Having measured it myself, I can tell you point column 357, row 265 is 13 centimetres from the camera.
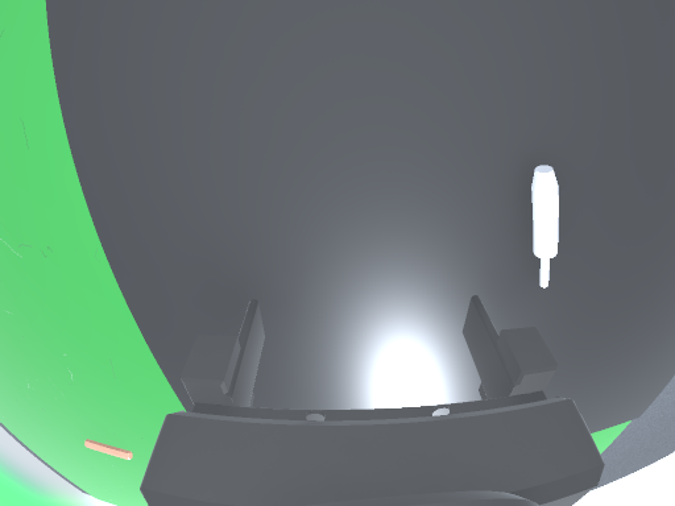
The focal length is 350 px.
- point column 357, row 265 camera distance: 13 centimetres
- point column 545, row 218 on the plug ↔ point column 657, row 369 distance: 21.7 centimetres
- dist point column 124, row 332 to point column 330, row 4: 17.3 centimetres
